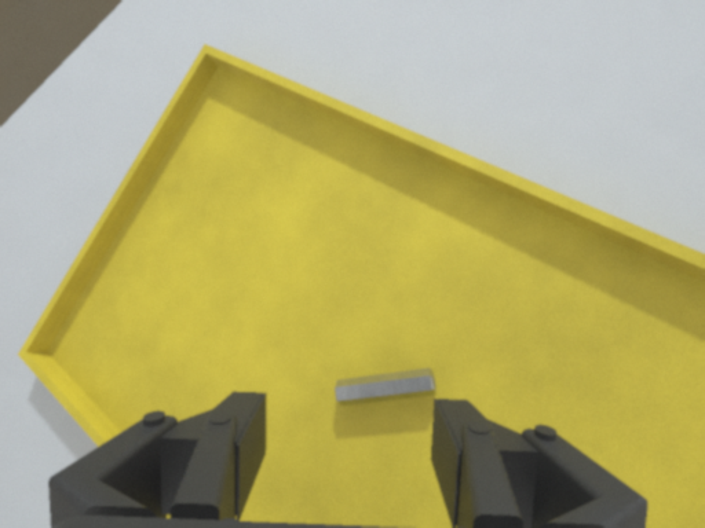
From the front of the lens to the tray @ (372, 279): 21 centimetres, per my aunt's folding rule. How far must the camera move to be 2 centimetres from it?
That would be 19 centimetres.
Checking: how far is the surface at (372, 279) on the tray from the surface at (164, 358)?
Straight line: 14.2 centimetres.
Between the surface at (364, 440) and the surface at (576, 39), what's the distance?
Straight line: 23.8 centimetres.
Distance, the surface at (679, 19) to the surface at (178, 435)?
I get 28.5 centimetres.
